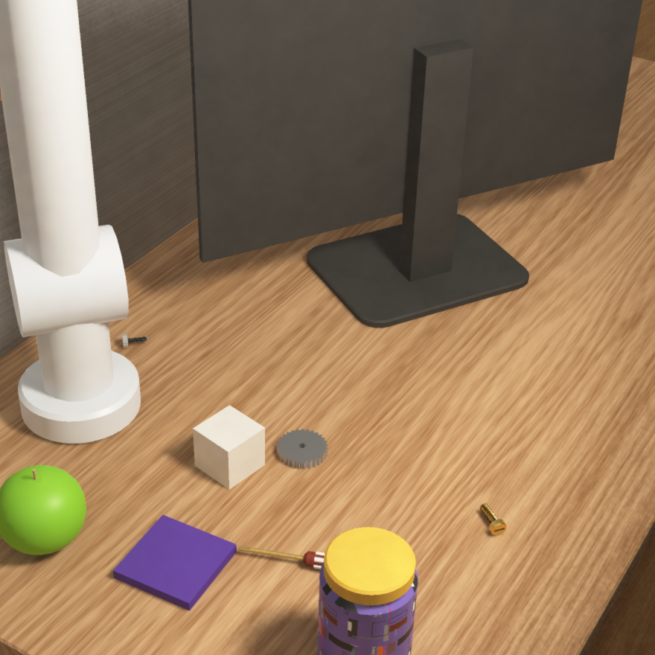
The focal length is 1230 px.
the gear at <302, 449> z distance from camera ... 45.6in.
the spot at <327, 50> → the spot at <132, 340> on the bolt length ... 14.2in.
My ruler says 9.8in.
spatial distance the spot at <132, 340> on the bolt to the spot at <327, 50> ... 9.8in.
